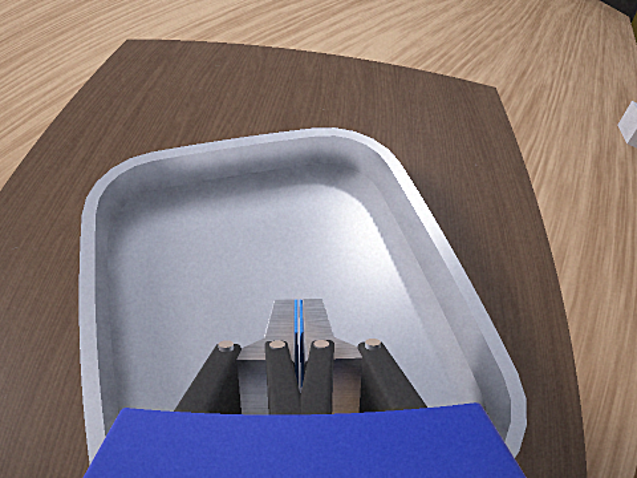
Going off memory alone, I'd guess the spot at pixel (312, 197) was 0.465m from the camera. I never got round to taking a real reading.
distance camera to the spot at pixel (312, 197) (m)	0.238
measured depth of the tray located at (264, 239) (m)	0.216
